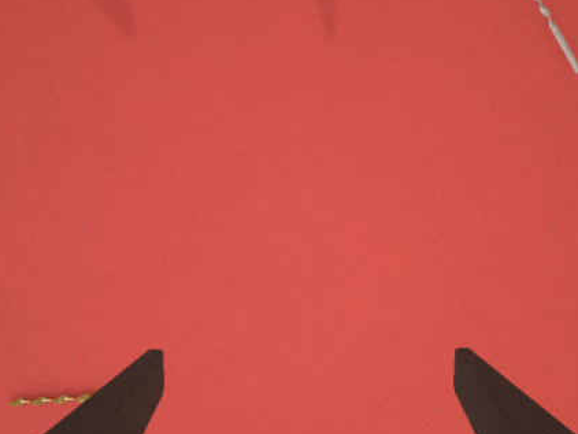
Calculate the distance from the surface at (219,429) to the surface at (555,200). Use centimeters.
20.6 cm
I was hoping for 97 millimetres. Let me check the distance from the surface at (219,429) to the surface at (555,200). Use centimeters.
20.6 cm
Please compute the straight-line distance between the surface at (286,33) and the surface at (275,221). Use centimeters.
8.9 cm
